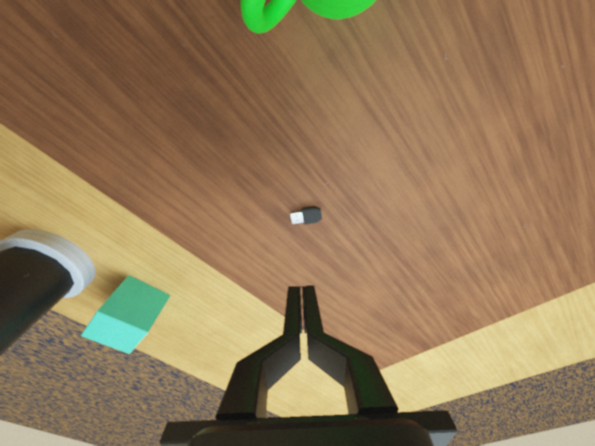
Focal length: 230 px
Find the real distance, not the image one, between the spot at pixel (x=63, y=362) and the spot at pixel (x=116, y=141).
2.783 m
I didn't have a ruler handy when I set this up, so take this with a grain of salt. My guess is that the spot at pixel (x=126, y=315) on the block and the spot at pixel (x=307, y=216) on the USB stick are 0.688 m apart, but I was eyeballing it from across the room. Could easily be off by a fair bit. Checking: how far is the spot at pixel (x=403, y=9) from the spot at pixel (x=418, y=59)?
0.033 m
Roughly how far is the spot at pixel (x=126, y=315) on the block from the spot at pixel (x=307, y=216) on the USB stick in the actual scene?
0.229 m
